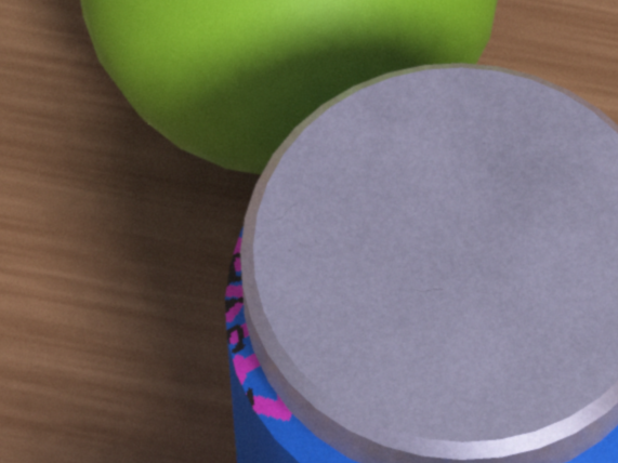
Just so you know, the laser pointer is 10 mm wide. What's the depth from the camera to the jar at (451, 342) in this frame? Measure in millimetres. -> 453 mm
